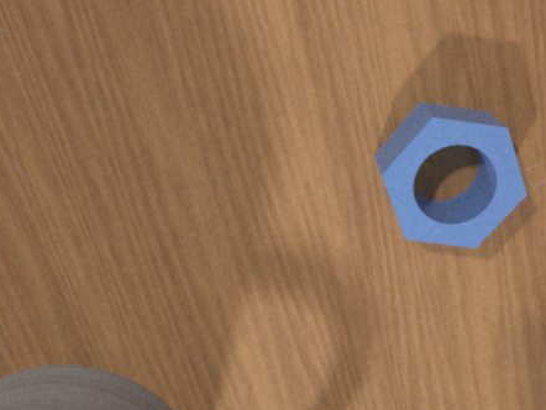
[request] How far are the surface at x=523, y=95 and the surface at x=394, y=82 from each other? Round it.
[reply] 3 centimeters or so.
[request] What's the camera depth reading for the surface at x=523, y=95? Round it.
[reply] Estimated at 17 centimeters.
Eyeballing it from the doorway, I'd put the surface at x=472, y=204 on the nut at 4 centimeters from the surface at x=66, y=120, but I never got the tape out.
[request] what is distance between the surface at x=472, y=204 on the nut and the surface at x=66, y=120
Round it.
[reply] It's about 11 centimeters.
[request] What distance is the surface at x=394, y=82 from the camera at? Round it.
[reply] Somewhere near 17 centimeters.
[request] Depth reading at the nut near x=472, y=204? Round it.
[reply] Around 17 centimeters.
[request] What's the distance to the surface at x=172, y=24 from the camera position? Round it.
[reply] About 17 centimeters from the camera.
